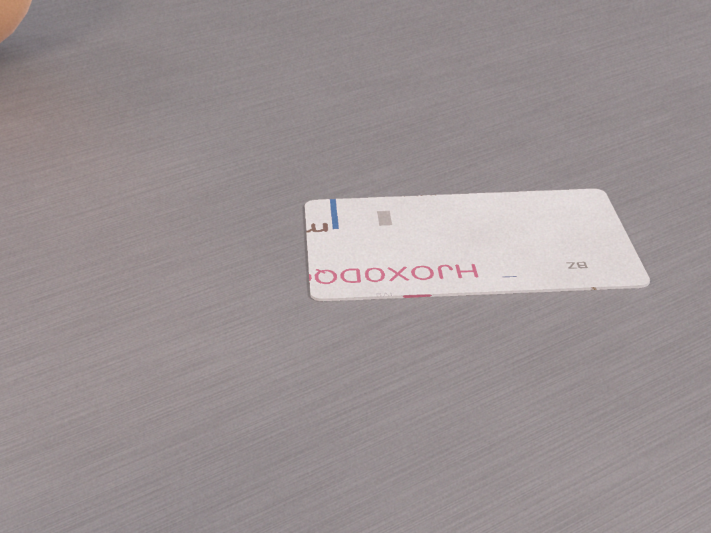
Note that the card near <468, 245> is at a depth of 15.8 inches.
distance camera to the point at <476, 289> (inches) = 14.9
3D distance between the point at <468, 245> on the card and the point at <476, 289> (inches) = 1
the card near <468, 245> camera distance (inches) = 15.8
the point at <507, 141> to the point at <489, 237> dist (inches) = 3
